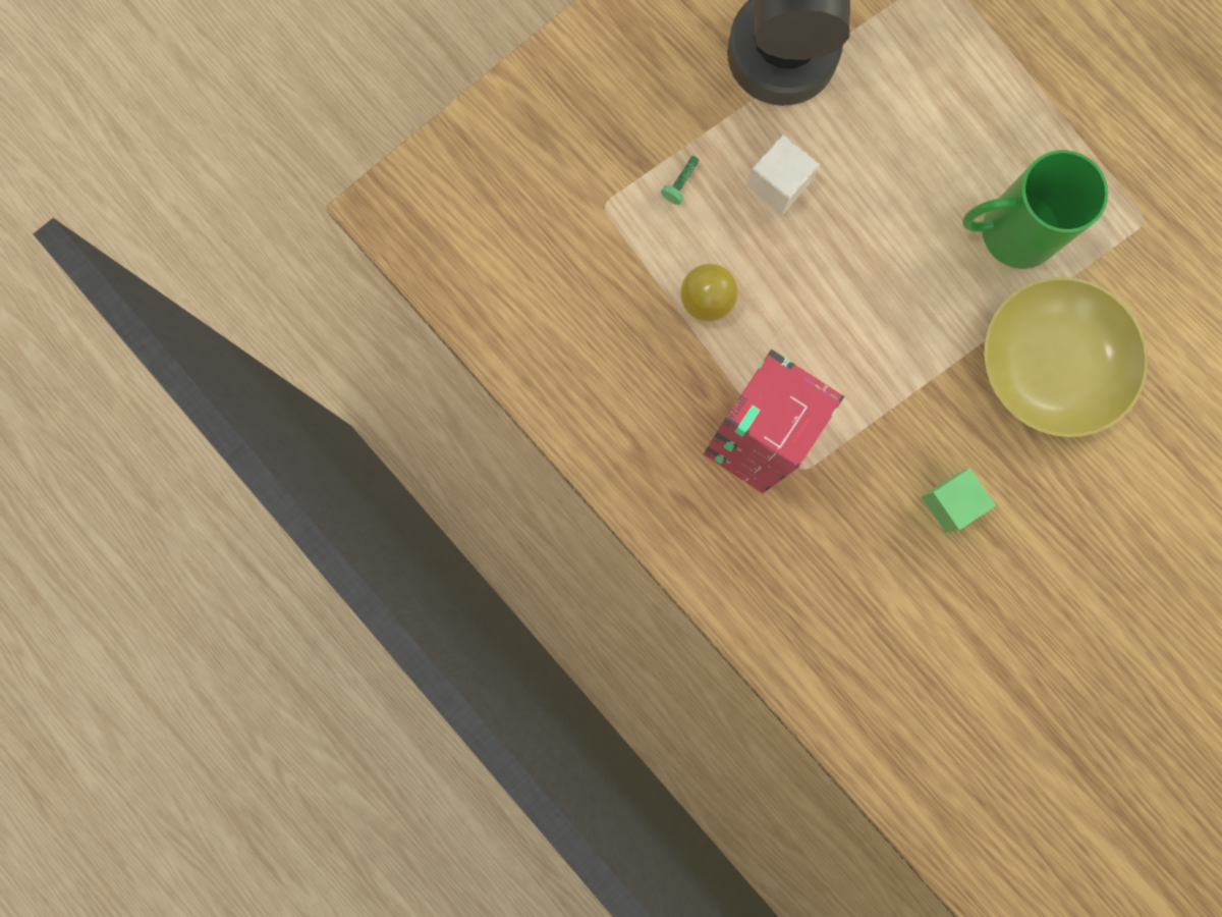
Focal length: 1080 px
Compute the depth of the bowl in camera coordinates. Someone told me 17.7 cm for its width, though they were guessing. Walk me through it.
Actual size ≈ 15.6 cm
Endpoints: (985, 357), (1147, 357)
Size in the image = 1147 - 985 = 162 px
Distance from the camera = focal length · actual size / size in the image = 1080 · 15.6 / 162 = 104.0 cm
